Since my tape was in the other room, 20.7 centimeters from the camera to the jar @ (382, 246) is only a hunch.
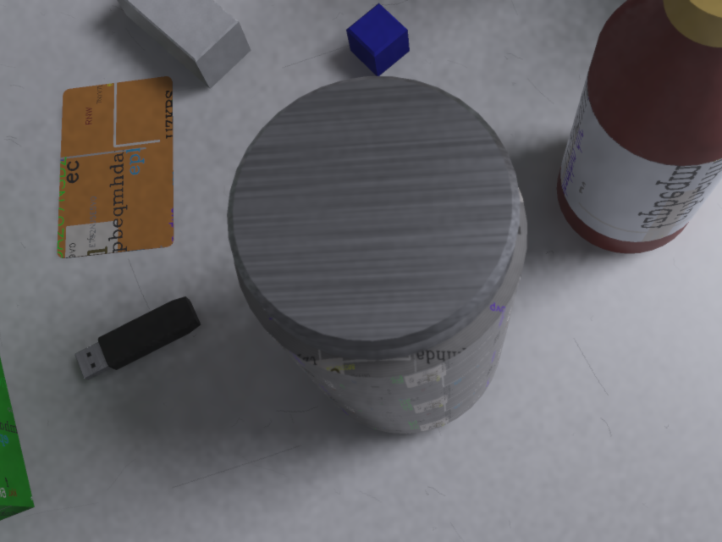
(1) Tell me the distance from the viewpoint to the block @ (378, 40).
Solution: Approximately 37 centimeters.
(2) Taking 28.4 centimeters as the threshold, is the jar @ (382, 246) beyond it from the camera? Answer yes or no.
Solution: No.
